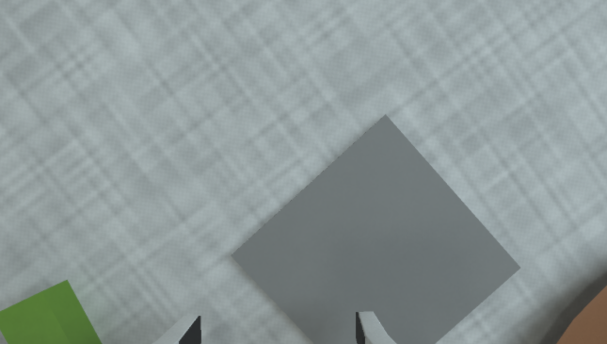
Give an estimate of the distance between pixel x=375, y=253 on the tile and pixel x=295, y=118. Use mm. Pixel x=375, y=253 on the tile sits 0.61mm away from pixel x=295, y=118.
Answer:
About 70mm, going by the photo. Is 0.61mm a typo?
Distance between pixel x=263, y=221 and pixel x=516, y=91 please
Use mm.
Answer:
around 127mm
